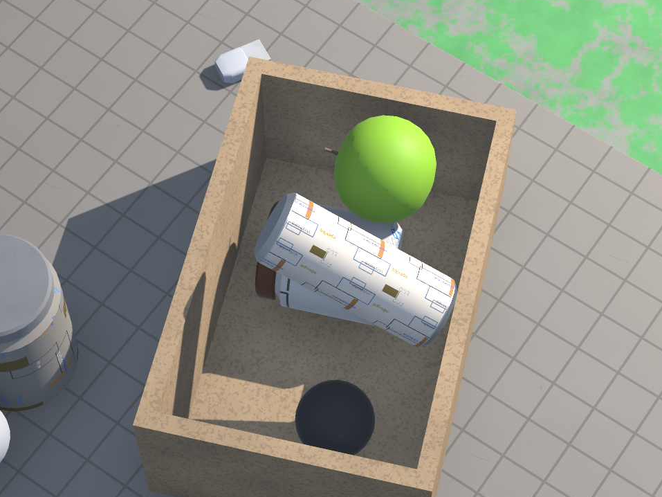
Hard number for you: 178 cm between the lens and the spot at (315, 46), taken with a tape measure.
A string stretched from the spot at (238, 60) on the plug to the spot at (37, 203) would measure 24 cm.
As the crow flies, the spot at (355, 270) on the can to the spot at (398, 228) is 15 cm.
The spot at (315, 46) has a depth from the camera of 178 cm.
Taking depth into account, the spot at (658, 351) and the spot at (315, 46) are 46 cm apart.
